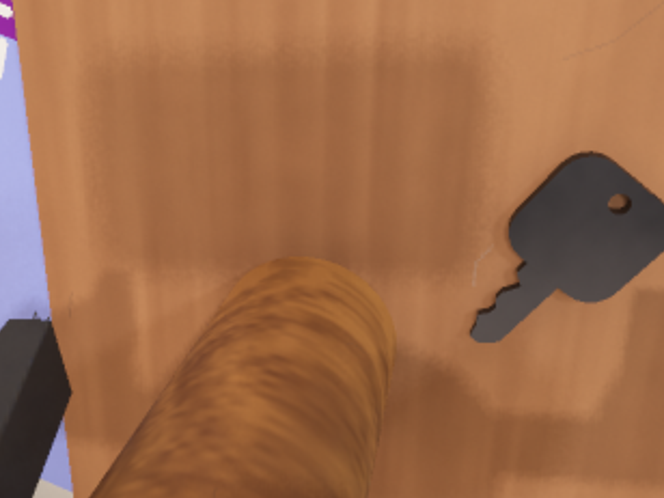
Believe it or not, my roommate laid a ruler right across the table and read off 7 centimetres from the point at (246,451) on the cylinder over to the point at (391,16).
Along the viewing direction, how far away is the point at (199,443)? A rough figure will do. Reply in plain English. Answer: The camera sees the point at (199,443) at a depth of 9 centimetres.
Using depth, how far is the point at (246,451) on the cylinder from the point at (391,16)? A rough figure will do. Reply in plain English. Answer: A string stretched from the point at (246,451) on the cylinder to the point at (391,16) would measure 7 centimetres.
